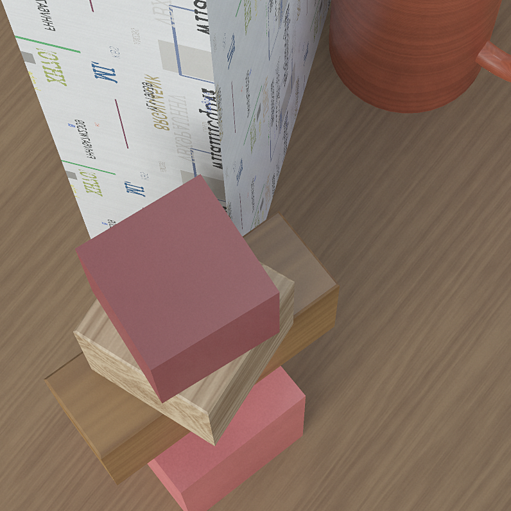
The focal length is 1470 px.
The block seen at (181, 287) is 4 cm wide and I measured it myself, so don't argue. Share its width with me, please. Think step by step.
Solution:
Actual size = 4.0 cm (from the question)
Answer: 4.0 cm
